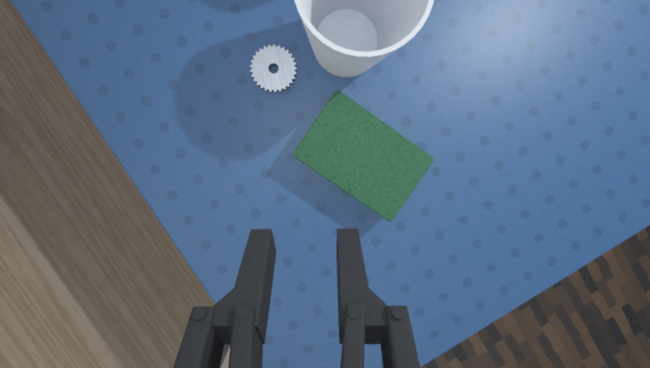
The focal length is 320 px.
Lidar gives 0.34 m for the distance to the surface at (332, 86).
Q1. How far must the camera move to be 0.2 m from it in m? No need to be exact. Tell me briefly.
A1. That comes to 0.14 m.

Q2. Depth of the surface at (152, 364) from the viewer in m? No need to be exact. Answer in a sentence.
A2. Measured from the camera, the surface at (152, 364) is 0.64 m away.

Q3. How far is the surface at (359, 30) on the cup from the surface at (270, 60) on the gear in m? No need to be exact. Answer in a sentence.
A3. The surface at (359, 30) on the cup and the surface at (270, 60) on the gear are 0.1 m apart.

